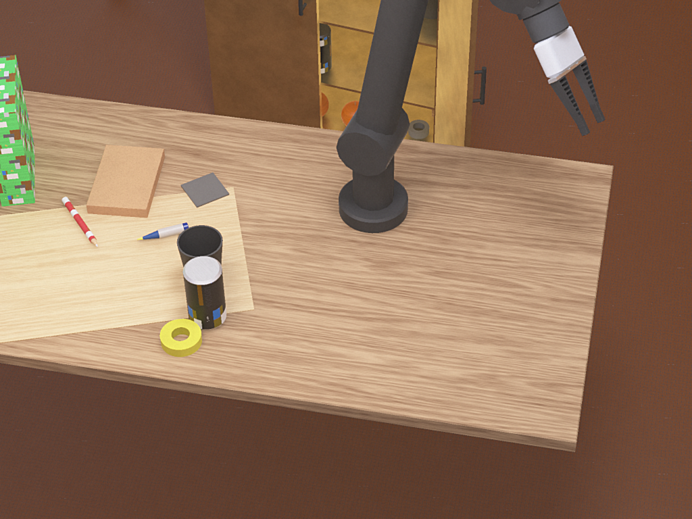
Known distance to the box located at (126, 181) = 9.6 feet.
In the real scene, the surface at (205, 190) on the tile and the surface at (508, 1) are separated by 2.4 feet, point to point.
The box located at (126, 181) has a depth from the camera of 9.6 feet.
